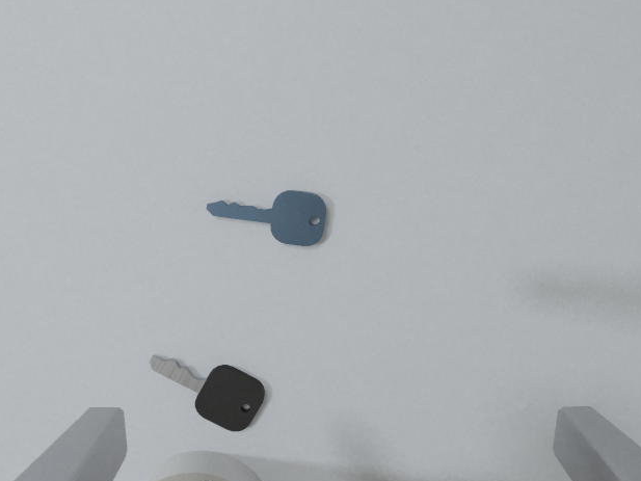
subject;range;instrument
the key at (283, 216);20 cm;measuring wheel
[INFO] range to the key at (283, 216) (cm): 20
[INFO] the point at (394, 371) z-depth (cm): 21.7
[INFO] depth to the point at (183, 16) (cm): 18.8
